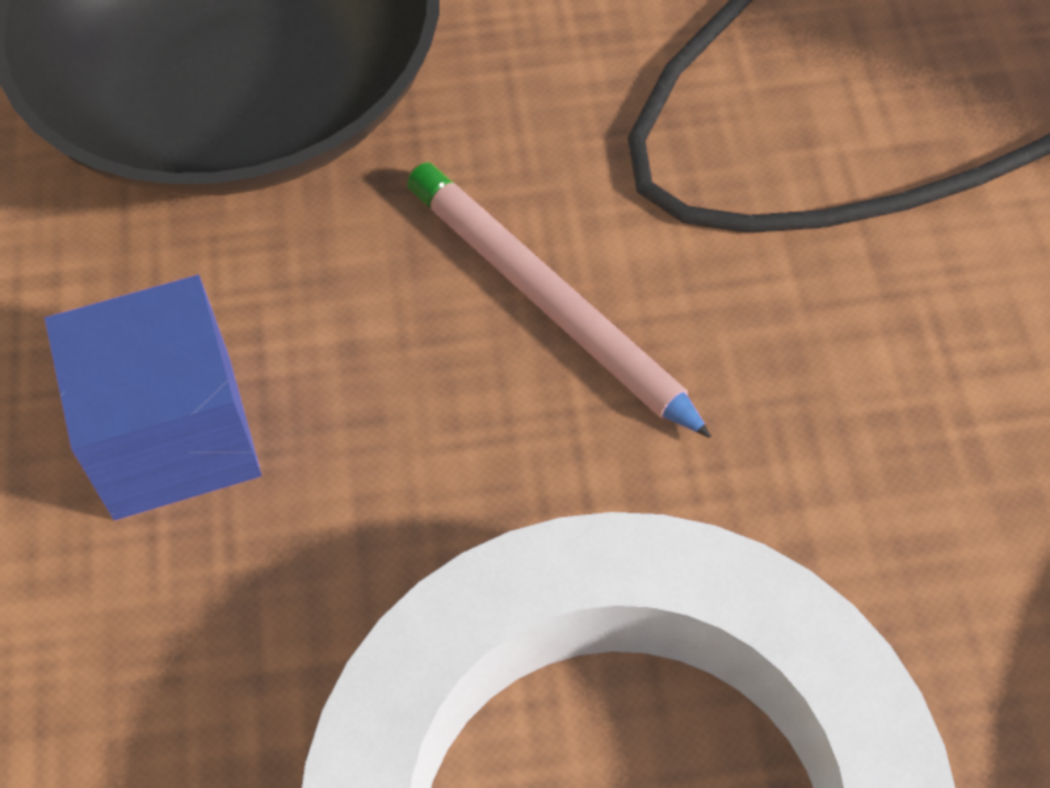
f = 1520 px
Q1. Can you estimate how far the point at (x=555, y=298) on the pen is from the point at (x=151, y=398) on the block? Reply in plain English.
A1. Roughly 9.1 centimetres.

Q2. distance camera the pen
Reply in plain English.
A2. I'd estimate 33.6 centimetres.

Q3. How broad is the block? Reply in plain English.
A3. It measures about 3.3 centimetres.

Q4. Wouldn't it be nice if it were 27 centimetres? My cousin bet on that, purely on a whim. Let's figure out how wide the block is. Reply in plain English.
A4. Probably around 3.3 centimetres.

